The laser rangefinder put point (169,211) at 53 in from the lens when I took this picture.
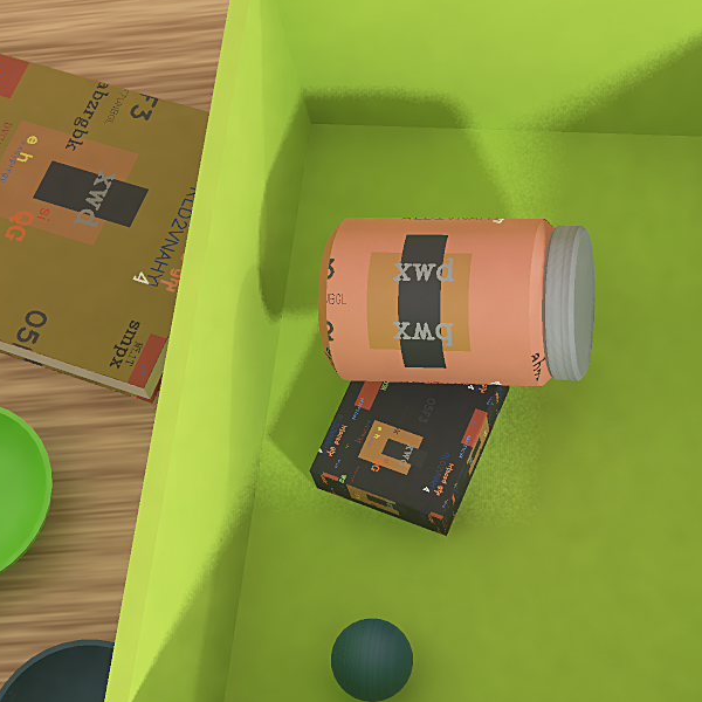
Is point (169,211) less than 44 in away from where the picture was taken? Nope
